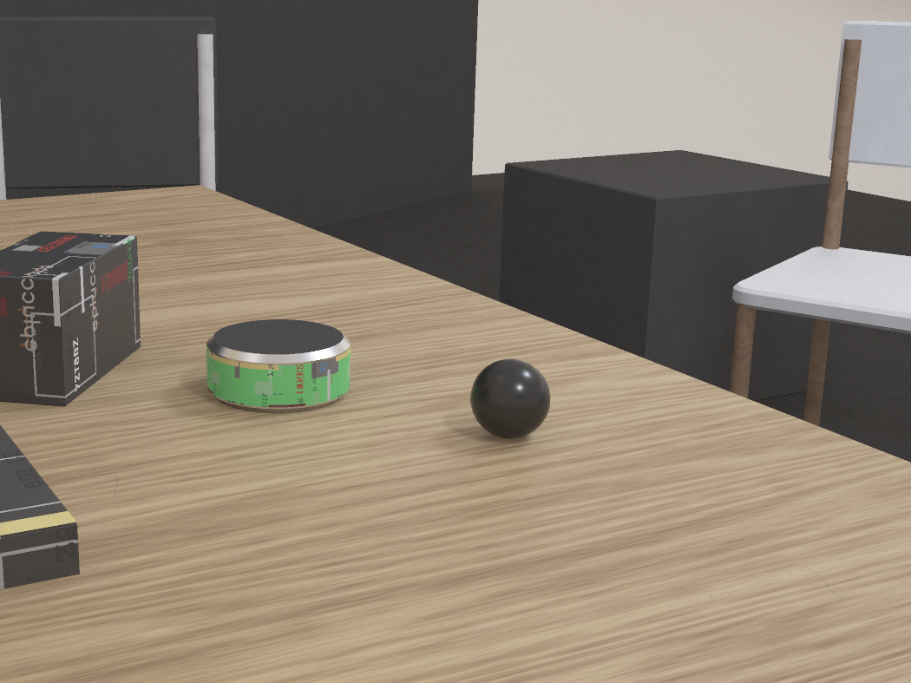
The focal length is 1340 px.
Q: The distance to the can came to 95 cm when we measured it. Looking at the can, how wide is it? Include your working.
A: Depth ~ 95.0 cm (given)
Endpoints: (206, 366), (350, 366)
Size in the image = 350 - 206 = 144 px
Real size = depth * size in the image / focal length = 95.0 * 144 / 1340 = 10.2 cm
